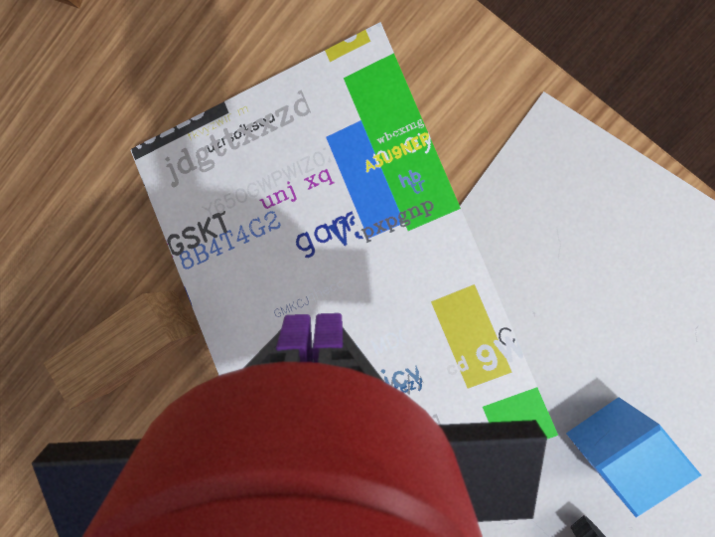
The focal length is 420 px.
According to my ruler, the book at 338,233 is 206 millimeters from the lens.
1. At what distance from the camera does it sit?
206 millimeters
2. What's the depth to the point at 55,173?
252 millimeters
